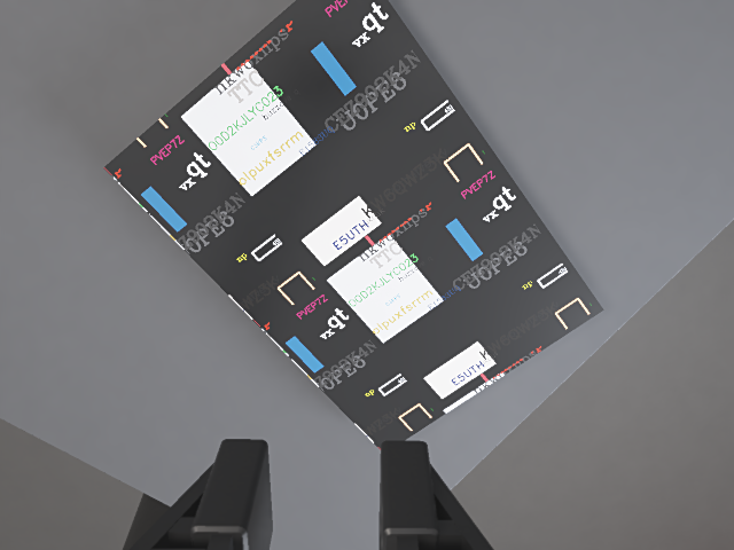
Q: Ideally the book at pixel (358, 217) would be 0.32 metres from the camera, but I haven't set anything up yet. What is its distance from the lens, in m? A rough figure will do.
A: 0.33
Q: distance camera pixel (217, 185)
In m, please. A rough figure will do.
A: 0.32
